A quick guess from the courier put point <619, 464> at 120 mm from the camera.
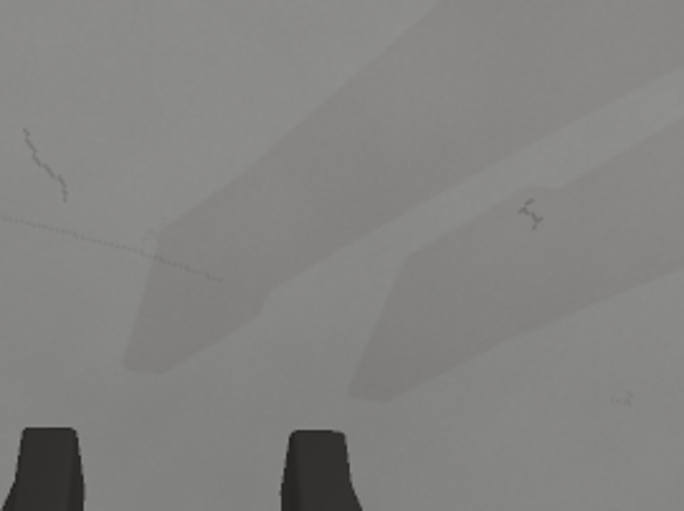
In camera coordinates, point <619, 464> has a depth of 153 mm.
